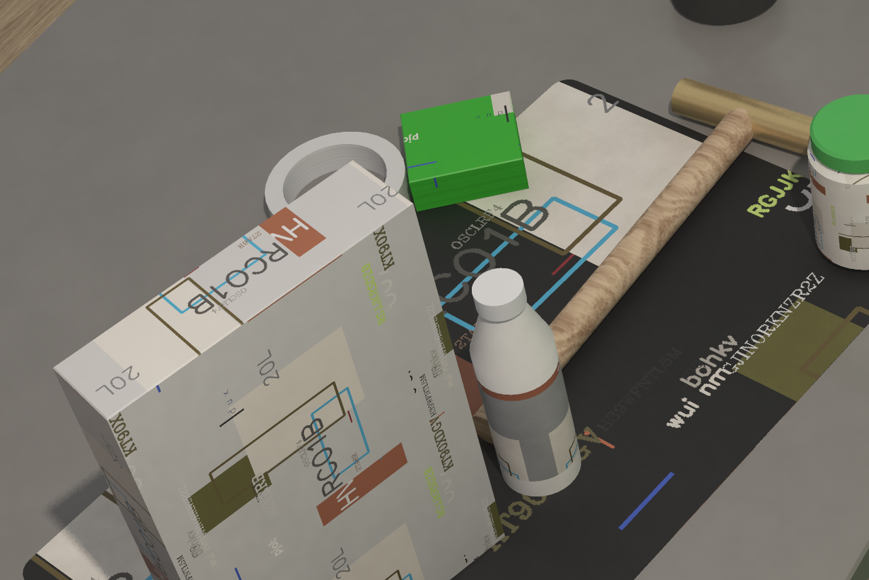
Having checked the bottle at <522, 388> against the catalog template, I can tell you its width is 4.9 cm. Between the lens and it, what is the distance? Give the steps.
Physical size ≈ 4.9 cm, as given
Endpoints: (480, 391), (561, 372)
Size in the image = √((561 - 480)² + (391 - 372)²) = 83 px
Focal length ≈ 2140 px
Distance = focal length · physical size / size in the image = 2140 · 4.9 / 83 = 126.3 cm
